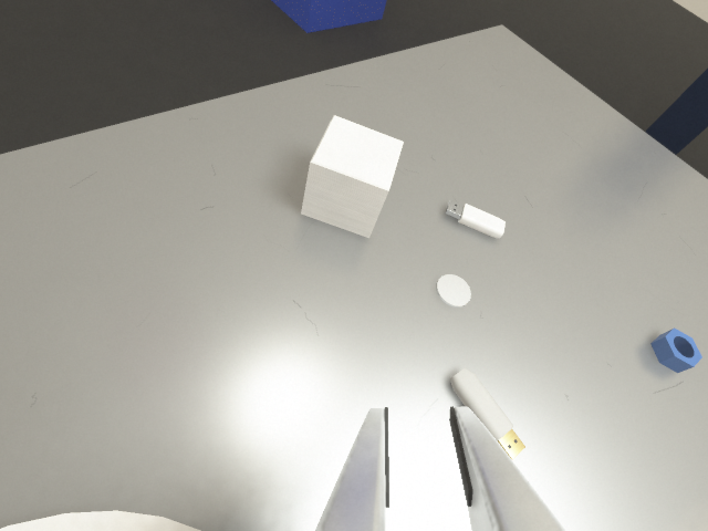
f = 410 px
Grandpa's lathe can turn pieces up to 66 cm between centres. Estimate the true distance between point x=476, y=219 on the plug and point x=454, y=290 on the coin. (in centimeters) 6.6cm.
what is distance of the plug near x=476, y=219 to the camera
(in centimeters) 30.5cm.
